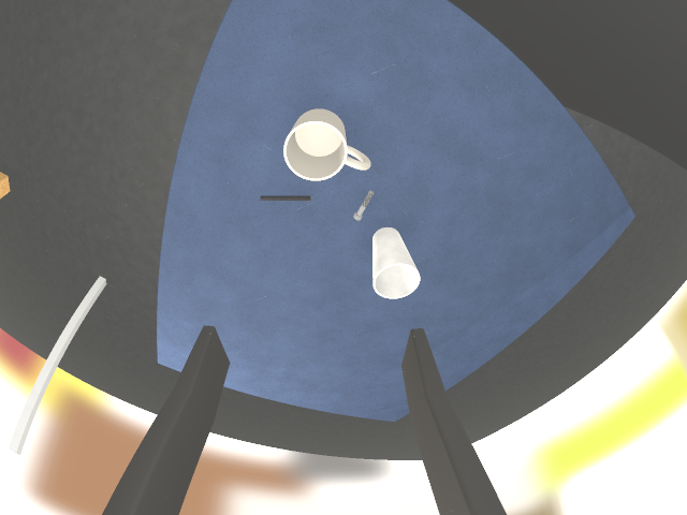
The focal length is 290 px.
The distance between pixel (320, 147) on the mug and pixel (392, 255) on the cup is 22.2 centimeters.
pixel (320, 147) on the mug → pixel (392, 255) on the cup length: 22.2 centimeters.
